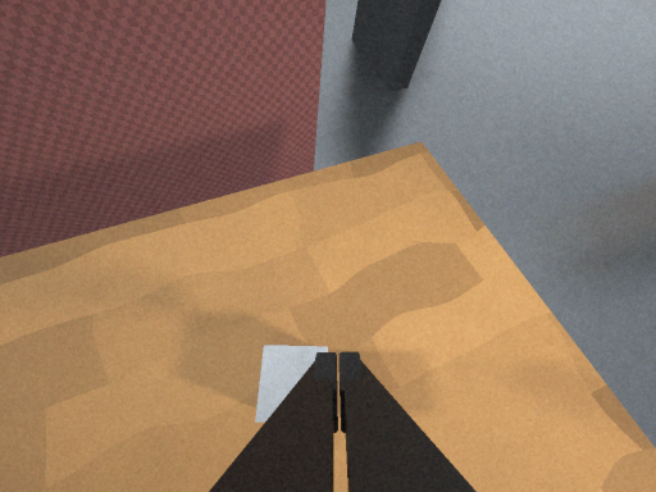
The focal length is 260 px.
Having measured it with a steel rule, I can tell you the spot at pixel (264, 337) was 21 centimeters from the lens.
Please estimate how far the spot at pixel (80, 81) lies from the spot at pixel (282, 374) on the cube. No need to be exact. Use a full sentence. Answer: As the crow flies, the spot at pixel (282, 374) on the cube to the spot at pixel (80, 81) is 54 centimeters.
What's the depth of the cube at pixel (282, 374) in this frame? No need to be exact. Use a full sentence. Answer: Seen from the camera, the cube at pixel (282, 374) lies at a depth of 16 centimeters.
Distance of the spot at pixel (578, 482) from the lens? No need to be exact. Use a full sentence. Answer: The distance between the lens and the spot at pixel (578, 482) is 19 centimeters.
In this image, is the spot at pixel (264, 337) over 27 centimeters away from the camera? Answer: No
